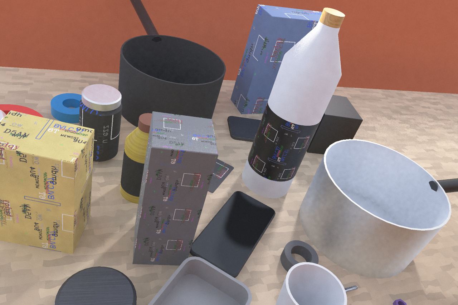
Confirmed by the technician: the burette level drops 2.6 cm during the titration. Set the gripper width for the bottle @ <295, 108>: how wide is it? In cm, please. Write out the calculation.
Depth: about 58.8 cm
Edges: (271, 90), (323, 114)
Size in pixels = sqrt((323 - 271)^2 + (114 - 90)^2) = 57 px
Focal length: about 390 px
Real size = depth * size in pixels / focal length = 58.8 * 57 / 390 = 8.6 cm
